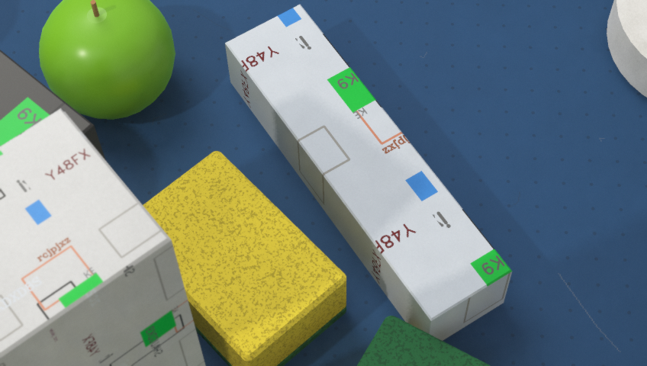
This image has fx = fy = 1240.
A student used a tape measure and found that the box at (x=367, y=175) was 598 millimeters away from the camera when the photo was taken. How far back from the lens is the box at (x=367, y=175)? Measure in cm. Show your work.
Depth = 59.8 cm (from the question)
There's nothing to calculate: the depth is 59.8 cm.
